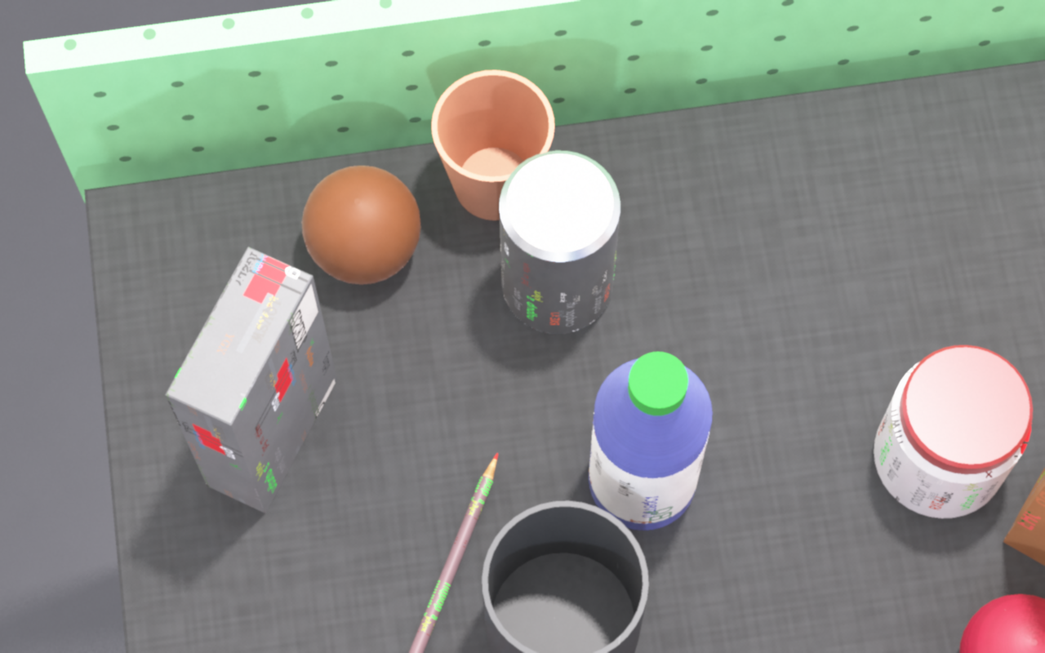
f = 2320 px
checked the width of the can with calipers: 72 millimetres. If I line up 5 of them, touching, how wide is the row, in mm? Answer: 360 millimetres
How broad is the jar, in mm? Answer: roughly 84 millimetres
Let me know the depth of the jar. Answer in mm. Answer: roughly 1408 millimetres
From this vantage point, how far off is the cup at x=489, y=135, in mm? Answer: roughly 1573 millimetres
